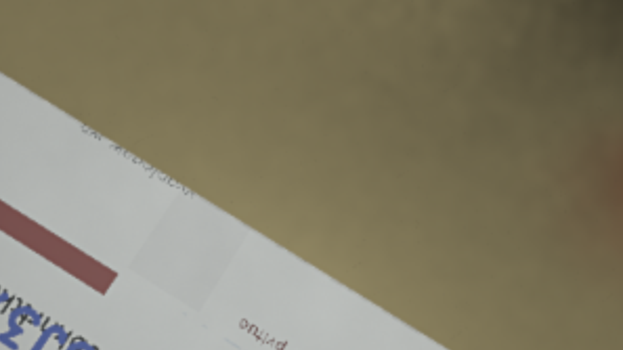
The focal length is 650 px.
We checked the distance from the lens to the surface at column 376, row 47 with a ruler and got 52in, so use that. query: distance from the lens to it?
52in
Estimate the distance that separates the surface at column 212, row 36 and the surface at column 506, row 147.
Approx. 23.2in
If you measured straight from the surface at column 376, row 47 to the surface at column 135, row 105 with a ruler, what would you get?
Approx. 19in
